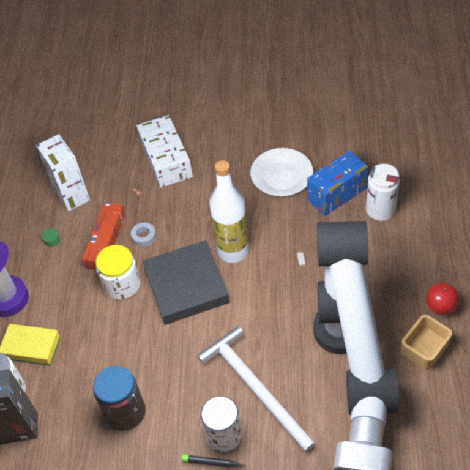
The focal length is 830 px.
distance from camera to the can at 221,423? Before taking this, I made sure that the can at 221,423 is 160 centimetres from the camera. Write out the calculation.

Depth ~ 160.0 cm (as stated)
So the depth is 160.0 cm.
